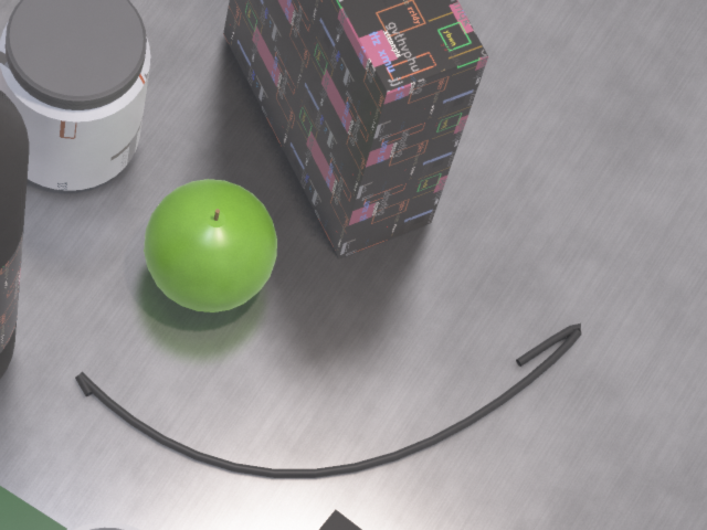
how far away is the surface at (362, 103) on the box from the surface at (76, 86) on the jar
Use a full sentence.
As the crow flies, the surface at (76, 86) on the jar to the surface at (362, 103) on the box is 0.16 metres.
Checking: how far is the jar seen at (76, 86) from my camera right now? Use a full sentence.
The camera depth at the jar seen at (76, 86) is 1.7 metres.
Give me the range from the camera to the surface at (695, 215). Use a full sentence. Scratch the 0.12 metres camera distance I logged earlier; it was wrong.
The range from the camera to the surface at (695, 215) is 1.84 metres.
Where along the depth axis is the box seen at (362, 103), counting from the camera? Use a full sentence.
The box seen at (362, 103) is at a depth of 1.66 metres.
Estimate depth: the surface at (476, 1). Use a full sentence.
The range from the camera to the surface at (476, 1) is 1.89 metres.
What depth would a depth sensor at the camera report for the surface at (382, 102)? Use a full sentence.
The distance from the camera to the surface at (382, 102) is 1.63 metres.
